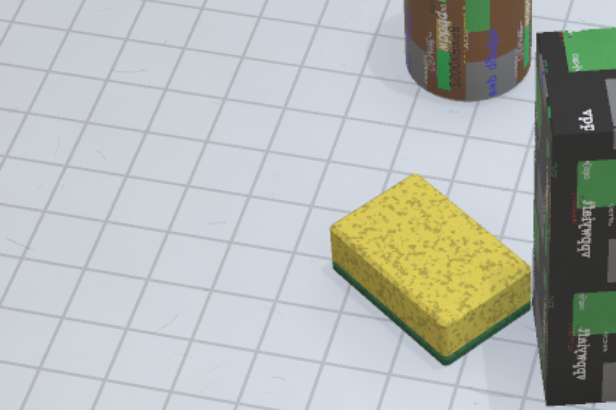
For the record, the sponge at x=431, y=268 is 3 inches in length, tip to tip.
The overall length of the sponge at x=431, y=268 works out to 3 inches.
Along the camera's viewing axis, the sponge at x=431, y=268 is 40 inches out.
